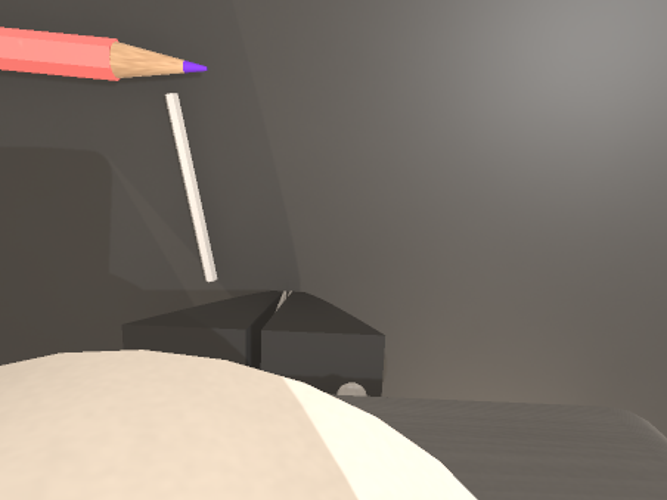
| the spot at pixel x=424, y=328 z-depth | 13.5 cm |
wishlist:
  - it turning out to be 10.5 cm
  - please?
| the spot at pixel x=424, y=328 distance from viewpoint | 13.5 cm |
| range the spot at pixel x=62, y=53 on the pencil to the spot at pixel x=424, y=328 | 11.7 cm |
